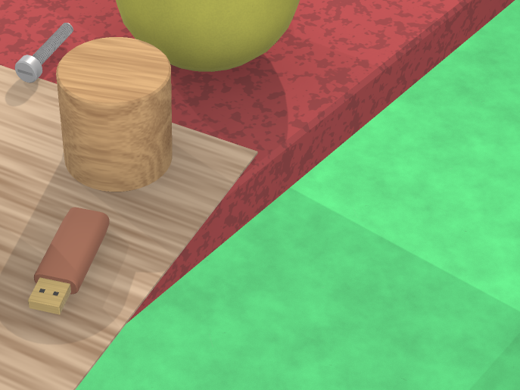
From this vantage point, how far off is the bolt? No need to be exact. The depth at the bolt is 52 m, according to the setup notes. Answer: That 52 m doesn't fit this picture. I'd estimate 52cm.
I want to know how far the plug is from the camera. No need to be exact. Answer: Roughly 44cm.
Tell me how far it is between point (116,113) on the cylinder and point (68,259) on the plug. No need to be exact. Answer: That's roughly 6cm.
